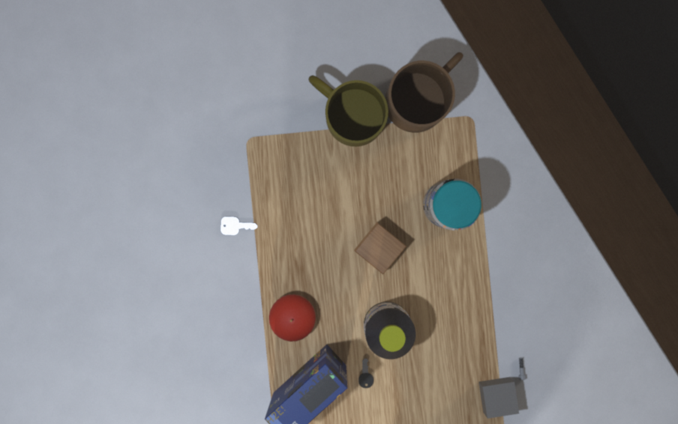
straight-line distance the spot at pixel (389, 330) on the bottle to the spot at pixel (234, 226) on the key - 0.9 feet.
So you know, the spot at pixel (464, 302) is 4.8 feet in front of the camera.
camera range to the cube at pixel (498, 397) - 4.7 feet.
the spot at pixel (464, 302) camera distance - 4.8 feet.
